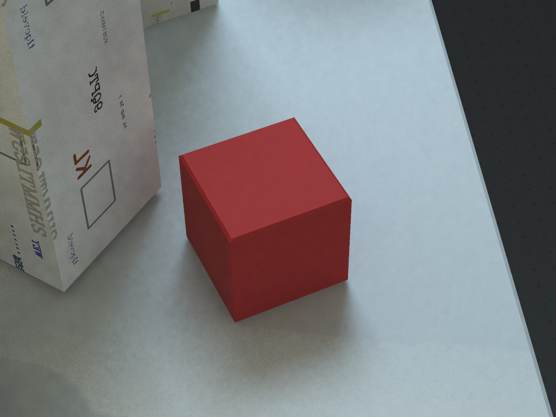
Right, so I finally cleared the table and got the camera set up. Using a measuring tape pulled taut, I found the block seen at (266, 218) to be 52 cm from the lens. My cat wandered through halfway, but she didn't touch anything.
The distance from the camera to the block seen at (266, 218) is 52 cm.
